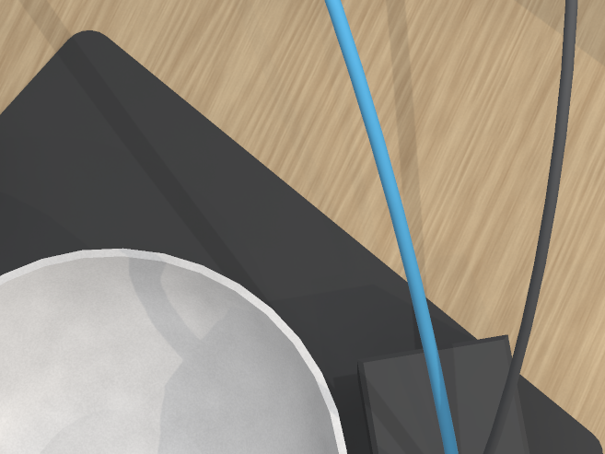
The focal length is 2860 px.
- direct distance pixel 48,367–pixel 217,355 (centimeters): 6.5
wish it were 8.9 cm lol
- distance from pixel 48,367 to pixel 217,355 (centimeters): 6.5
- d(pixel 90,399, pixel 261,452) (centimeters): 7
